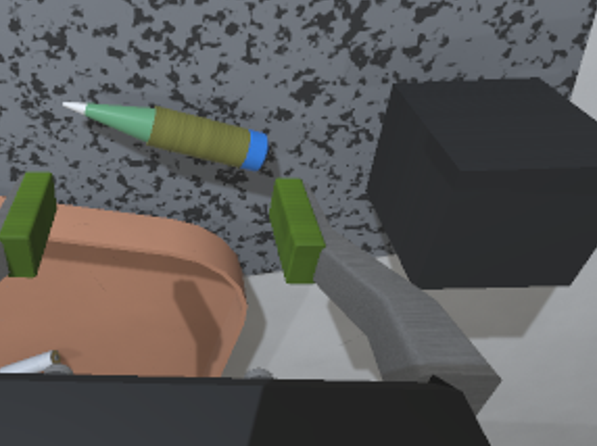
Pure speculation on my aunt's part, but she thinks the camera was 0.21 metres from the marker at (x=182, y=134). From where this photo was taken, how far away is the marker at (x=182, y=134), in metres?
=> 0.185
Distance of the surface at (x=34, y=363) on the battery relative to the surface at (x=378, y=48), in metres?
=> 0.271
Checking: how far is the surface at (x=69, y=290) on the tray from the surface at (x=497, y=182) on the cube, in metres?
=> 0.214
